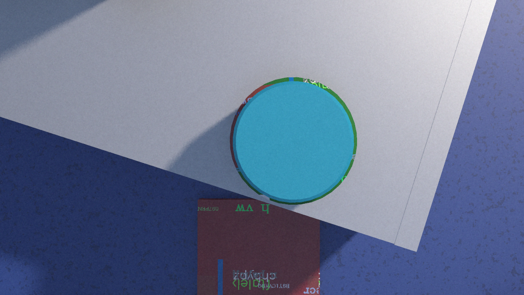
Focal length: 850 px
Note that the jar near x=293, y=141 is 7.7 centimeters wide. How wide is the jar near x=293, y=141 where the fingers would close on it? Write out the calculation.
Actual size = 7.7 cm (your figure)
There's nothing to calculate: the width is 7.7 cm.
